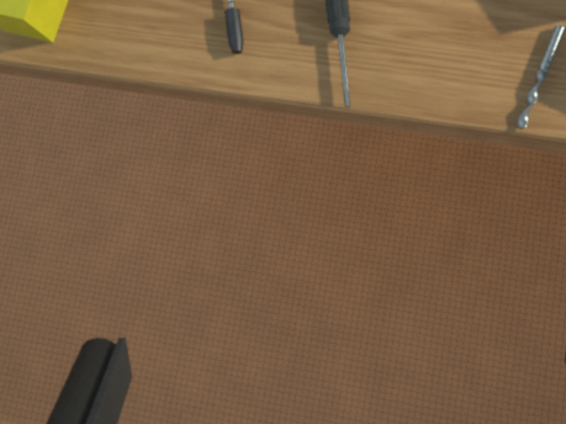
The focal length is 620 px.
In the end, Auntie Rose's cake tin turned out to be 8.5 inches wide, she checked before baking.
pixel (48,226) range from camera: 41.6 inches
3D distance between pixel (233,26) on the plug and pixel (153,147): 26.9 inches
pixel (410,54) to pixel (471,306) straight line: 25.5 inches
